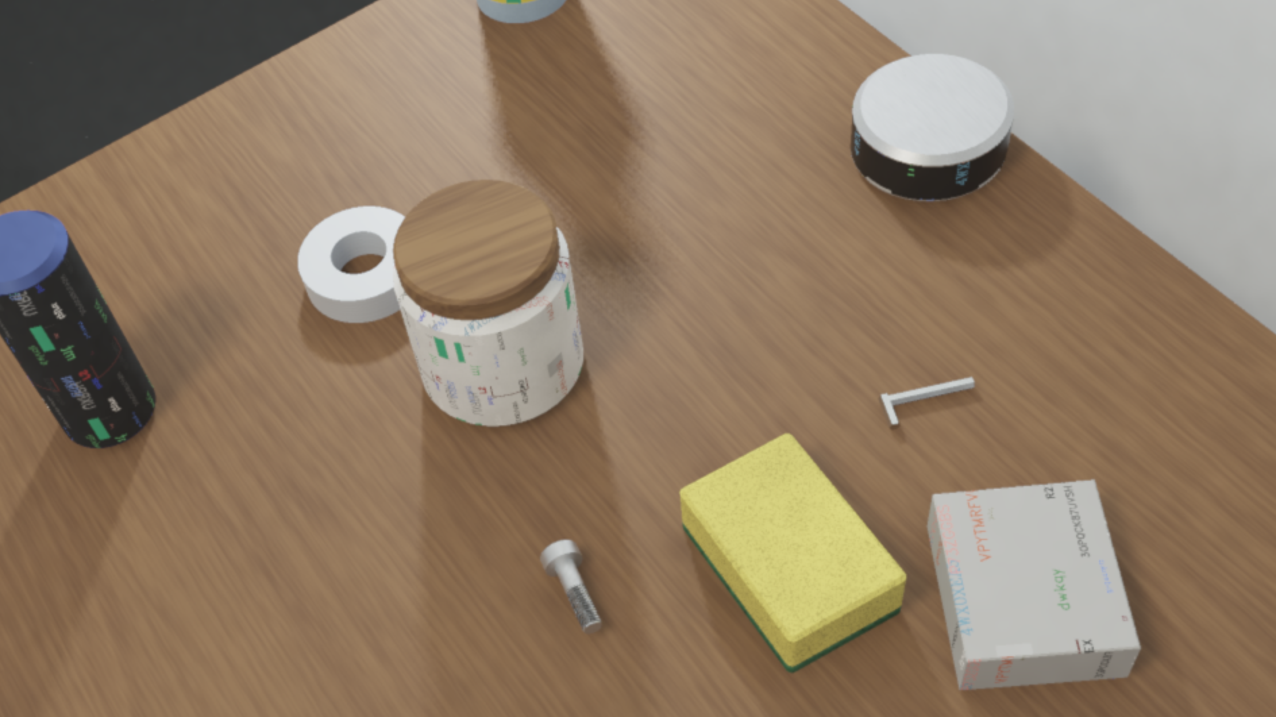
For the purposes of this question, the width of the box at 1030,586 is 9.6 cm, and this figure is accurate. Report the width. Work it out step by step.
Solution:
Actual span = 9.6 cm (from the question)
No estimate is needed, so the answer is 9.6 cm.
